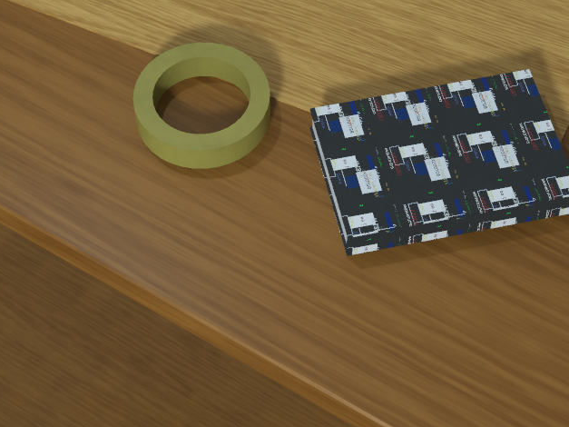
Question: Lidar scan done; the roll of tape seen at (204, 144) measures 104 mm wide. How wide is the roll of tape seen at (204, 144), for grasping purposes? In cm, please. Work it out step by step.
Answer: True size ≈ 10.4 cm (your figure)
There's nothing to calculate: the width is 10.4 cm.
